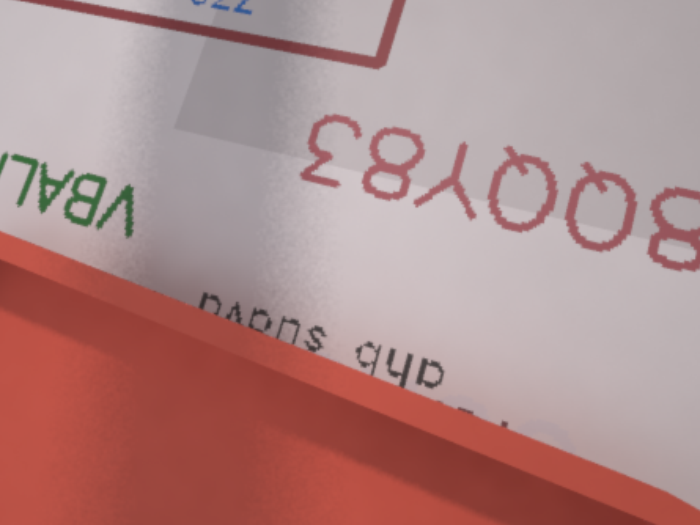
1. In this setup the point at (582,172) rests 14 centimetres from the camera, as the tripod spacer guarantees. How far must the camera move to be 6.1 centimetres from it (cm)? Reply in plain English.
That would be 7.9 centimetres.
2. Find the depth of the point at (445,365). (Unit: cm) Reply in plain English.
It's 13.3 centimetres away.
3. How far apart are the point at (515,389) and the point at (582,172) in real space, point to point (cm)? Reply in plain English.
5.4 centimetres
